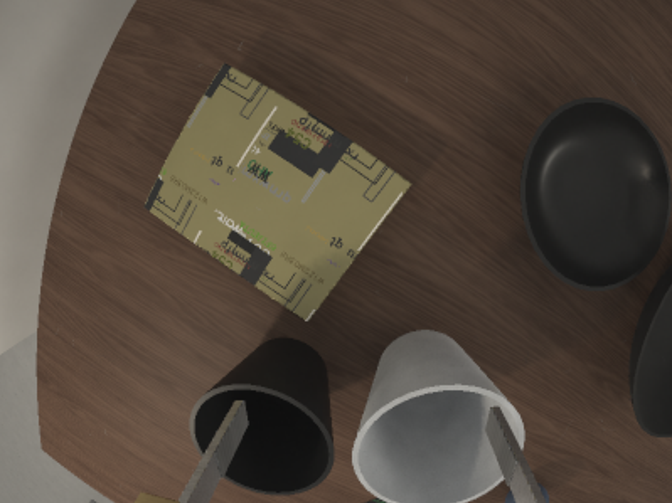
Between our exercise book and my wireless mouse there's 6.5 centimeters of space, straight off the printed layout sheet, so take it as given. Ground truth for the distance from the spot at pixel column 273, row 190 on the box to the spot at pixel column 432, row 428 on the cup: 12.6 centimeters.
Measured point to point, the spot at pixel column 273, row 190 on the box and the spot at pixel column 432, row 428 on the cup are 12.6 centimeters apart.
